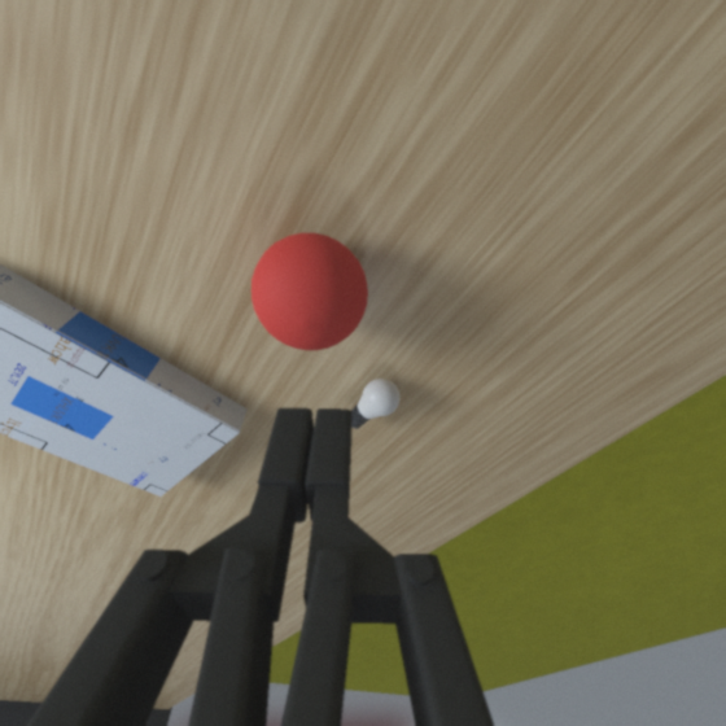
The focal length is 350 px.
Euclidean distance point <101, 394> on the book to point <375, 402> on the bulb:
202 mm.
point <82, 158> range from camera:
188 mm.
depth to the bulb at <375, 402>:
271 mm.
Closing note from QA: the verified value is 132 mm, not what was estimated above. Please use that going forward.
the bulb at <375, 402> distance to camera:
132 mm.
